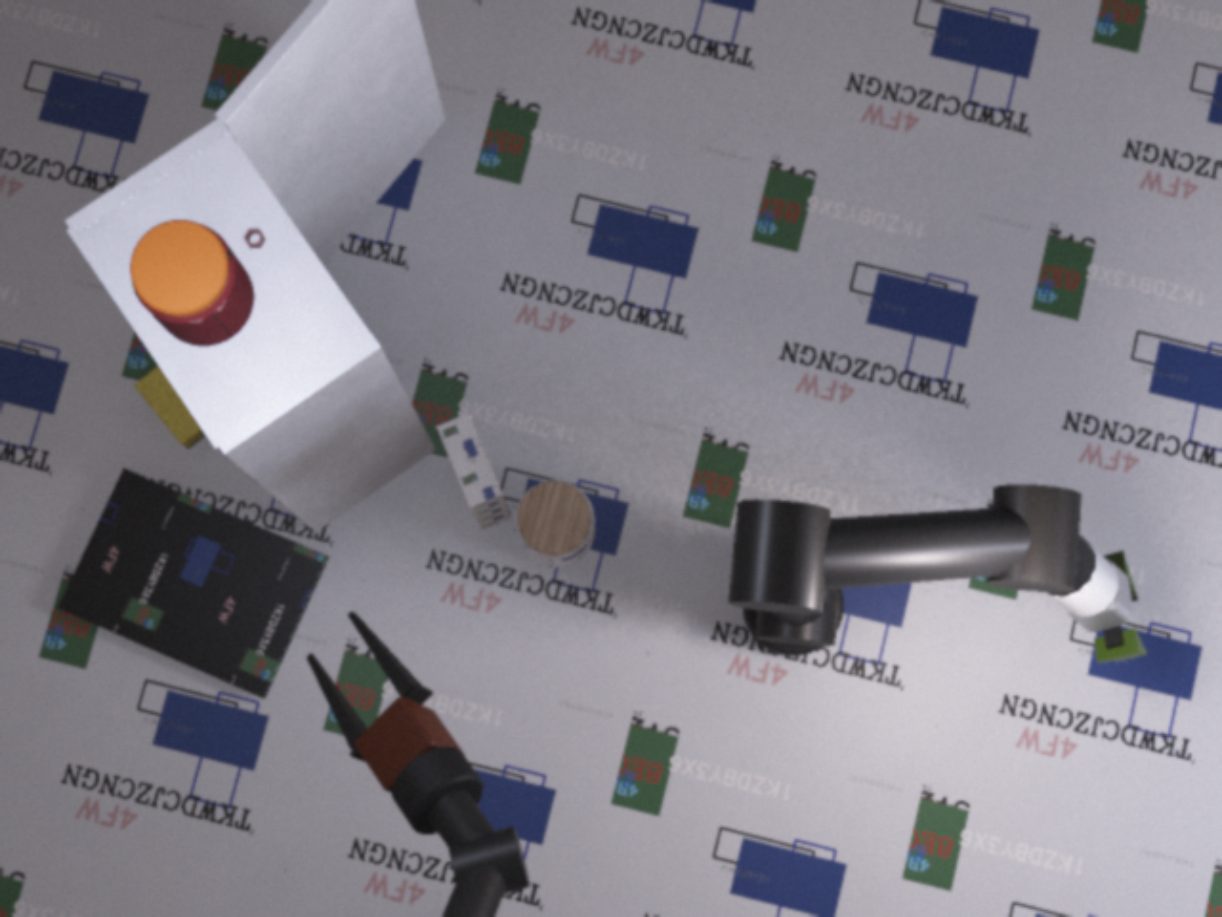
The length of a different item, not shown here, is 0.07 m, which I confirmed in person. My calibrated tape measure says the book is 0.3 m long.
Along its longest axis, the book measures 0.3 m.
